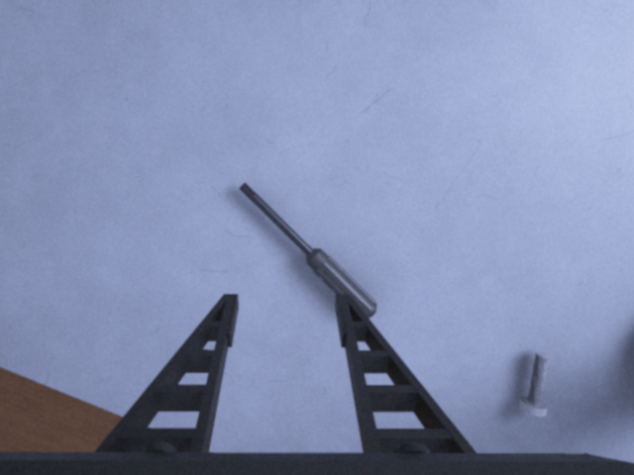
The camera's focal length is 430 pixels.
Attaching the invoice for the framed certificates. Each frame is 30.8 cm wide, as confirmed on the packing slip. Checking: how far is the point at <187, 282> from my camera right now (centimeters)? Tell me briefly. Maybe 28.4 cm.
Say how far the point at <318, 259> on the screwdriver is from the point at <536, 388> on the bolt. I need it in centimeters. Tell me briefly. 16.2 cm or so.
